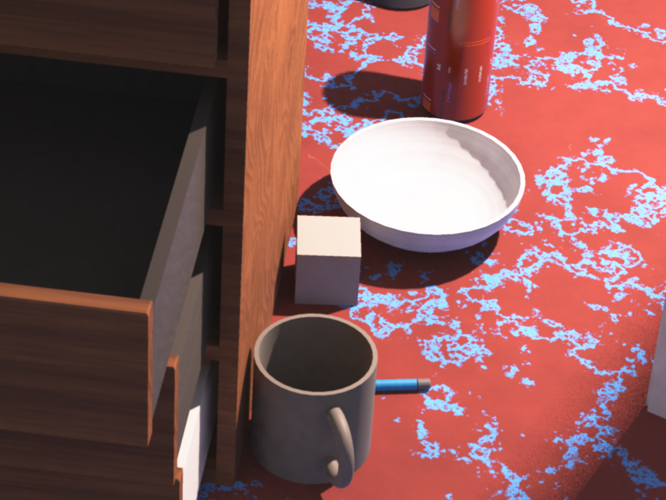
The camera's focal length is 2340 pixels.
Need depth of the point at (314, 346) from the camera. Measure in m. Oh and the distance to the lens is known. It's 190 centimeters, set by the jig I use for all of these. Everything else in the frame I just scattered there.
1.9m
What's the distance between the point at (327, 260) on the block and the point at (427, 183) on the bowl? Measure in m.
0.2m
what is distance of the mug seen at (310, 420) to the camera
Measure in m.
1.82m
